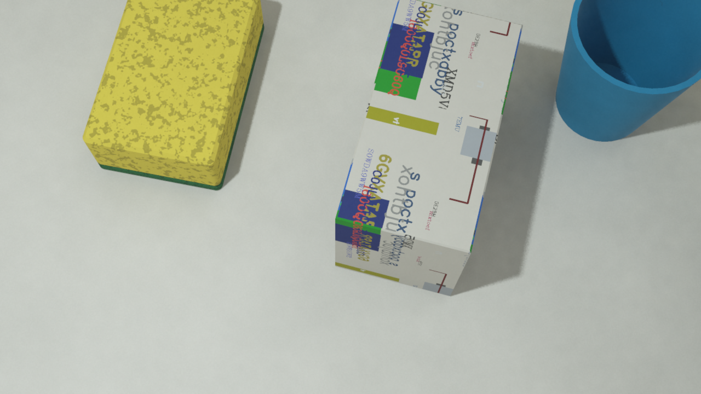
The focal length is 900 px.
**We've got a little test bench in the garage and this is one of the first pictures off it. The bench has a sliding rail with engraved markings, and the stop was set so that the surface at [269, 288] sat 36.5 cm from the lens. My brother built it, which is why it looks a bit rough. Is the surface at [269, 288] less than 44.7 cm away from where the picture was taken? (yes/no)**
Yes.

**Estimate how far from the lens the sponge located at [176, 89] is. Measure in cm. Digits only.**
36.3

